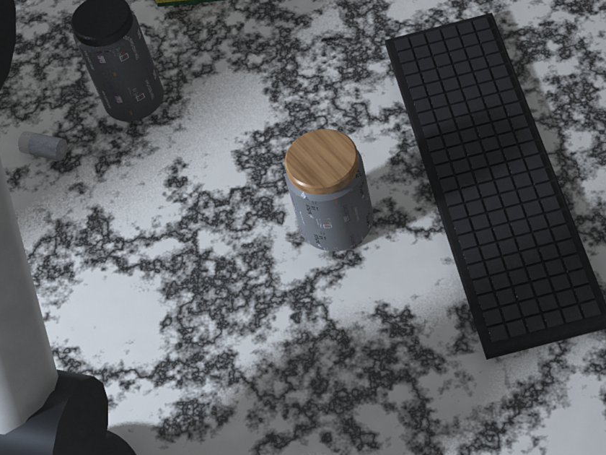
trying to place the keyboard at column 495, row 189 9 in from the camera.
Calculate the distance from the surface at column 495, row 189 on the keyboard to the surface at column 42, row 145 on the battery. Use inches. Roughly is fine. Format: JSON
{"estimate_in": 20}
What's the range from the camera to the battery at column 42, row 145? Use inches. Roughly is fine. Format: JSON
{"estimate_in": 61}
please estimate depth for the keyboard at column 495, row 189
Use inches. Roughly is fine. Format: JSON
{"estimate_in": 56}
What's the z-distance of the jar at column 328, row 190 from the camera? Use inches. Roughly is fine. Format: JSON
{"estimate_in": 52}
